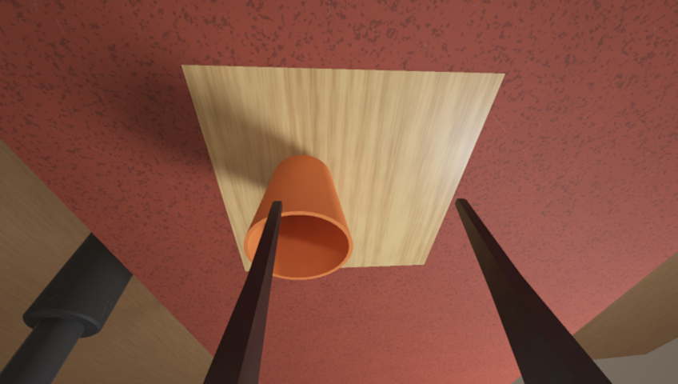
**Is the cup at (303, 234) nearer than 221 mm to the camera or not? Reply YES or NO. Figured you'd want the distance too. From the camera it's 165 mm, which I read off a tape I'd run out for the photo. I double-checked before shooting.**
YES

